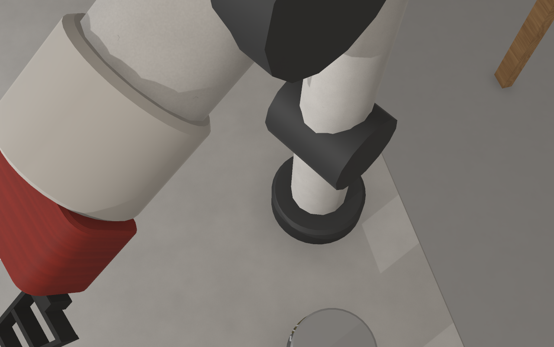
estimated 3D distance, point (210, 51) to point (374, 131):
0.268 meters
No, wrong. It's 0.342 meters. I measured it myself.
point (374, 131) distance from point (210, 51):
0.342 meters
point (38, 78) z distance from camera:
0.253 meters
